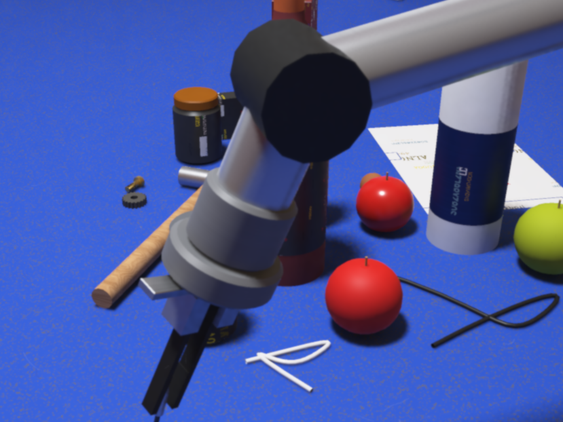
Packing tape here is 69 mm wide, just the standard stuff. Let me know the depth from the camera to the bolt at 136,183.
1082 mm
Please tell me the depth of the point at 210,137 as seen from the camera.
1138 mm
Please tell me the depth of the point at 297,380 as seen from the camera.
734 mm
